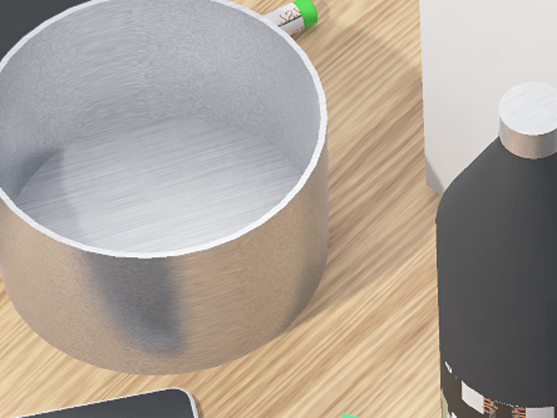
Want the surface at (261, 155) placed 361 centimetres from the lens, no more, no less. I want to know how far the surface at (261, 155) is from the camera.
Around 268 centimetres.

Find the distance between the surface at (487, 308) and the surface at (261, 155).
My estimate is 37 centimetres.

